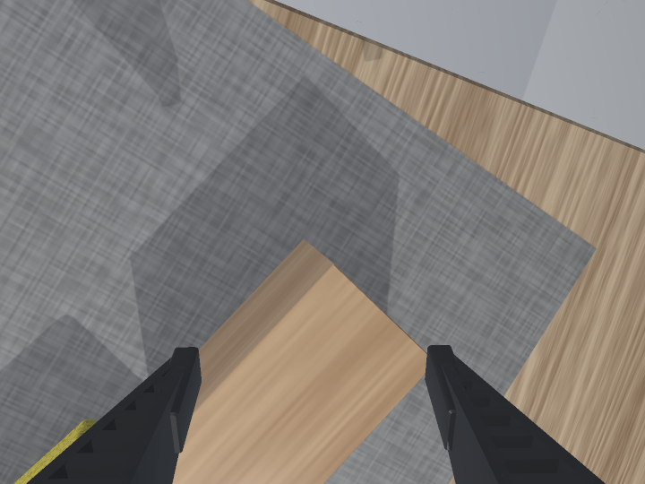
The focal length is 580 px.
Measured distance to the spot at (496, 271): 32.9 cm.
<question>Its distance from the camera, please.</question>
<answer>The camera is 32.9 cm from the spot at (496, 271).</answer>
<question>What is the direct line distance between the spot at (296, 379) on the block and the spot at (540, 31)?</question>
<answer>It comes to 145 cm.</answer>
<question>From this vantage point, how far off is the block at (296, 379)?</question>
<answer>The camera is 24 cm from the block at (296, 379).</answer>
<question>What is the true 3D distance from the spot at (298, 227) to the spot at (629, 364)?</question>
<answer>I get 22.4 cm.</answer>
